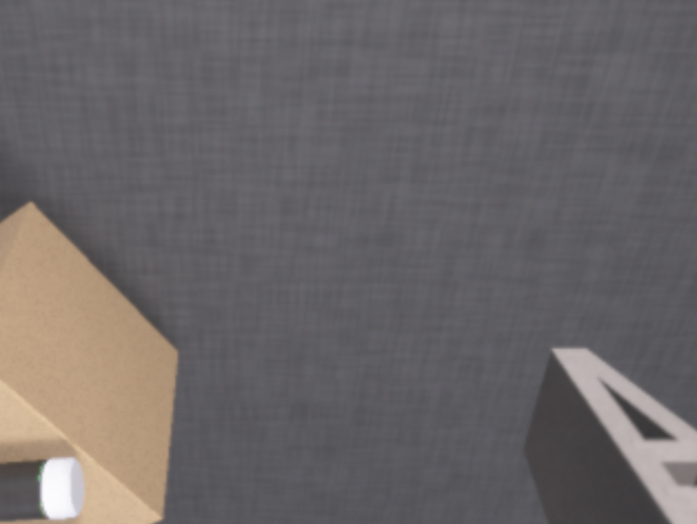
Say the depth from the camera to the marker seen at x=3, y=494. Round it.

About 0.23 m.

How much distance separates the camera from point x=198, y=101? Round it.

About 0.27 m.

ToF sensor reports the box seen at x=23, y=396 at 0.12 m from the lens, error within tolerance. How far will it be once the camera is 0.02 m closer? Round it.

0.1 m.

